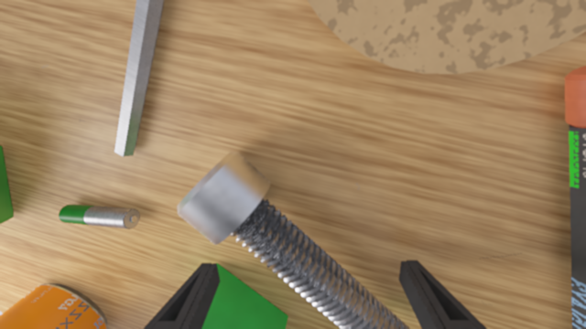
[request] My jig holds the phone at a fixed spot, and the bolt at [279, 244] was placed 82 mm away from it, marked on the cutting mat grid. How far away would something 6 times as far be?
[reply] 492 mm
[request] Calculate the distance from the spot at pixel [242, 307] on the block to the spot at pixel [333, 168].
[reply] approx. 83 mm
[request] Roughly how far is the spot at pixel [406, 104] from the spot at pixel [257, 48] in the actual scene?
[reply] approx. 47 mm
